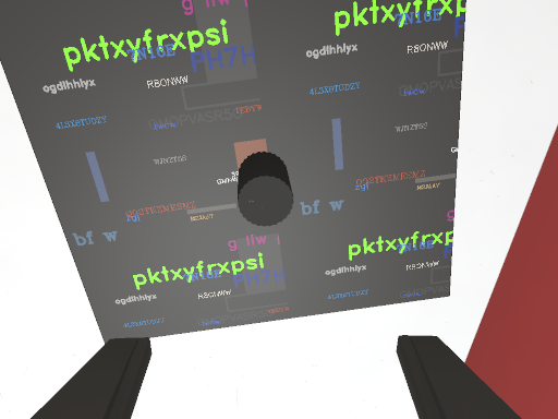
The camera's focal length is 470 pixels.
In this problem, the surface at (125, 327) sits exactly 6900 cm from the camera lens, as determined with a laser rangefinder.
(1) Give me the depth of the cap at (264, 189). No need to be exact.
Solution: 19 cm.
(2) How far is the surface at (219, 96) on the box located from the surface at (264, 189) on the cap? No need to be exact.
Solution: 5 cm.
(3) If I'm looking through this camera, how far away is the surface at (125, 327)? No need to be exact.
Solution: Roughly 26 cm. The 6900 cm figure must have the wrong number or unit.
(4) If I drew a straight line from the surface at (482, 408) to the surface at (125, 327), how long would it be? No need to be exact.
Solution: 21 cm.
